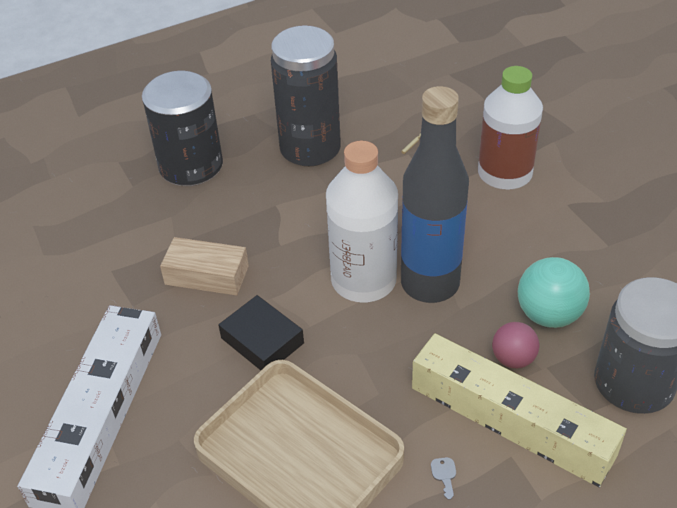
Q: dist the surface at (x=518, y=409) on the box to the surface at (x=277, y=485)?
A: 21.4 cm.
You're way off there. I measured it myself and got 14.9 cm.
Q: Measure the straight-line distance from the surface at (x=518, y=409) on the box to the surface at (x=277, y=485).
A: 14.9 cm.
